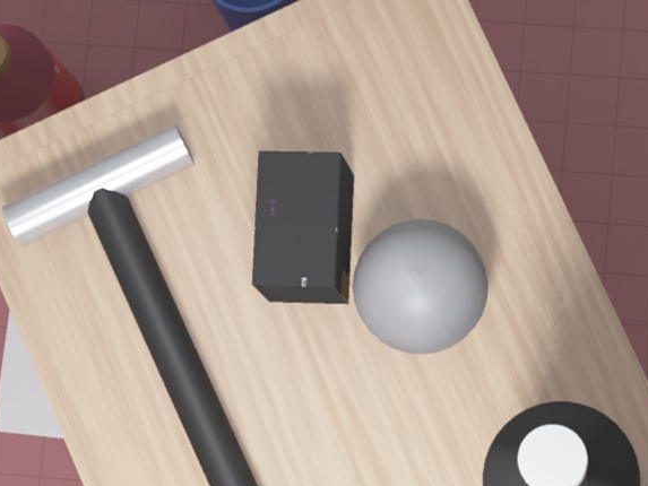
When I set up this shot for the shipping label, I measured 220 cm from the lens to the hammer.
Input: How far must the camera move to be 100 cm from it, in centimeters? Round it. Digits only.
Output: 120
